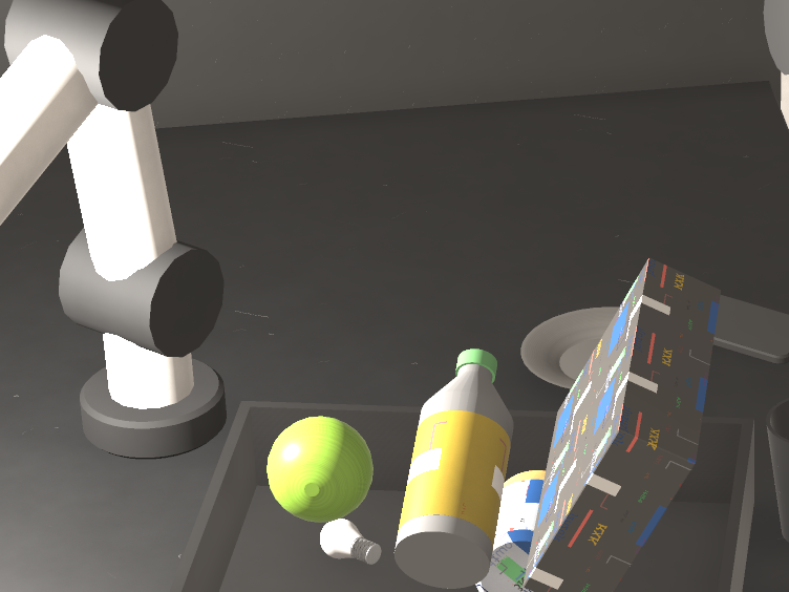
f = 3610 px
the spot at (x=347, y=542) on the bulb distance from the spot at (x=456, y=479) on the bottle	16 centimetres
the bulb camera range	273 centimetres
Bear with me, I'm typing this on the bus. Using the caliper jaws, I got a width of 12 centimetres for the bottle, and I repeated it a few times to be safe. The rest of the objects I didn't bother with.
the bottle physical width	12 centimetres
